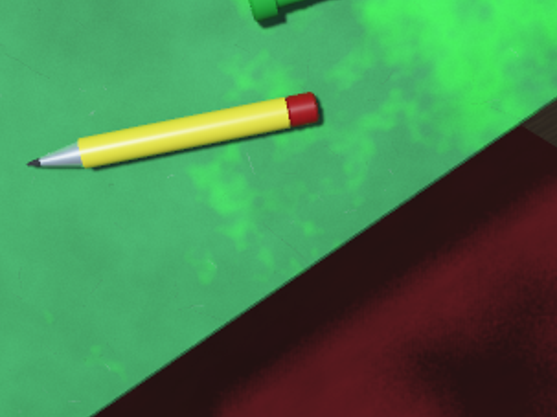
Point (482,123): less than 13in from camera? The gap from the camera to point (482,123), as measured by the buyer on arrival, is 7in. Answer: Yes
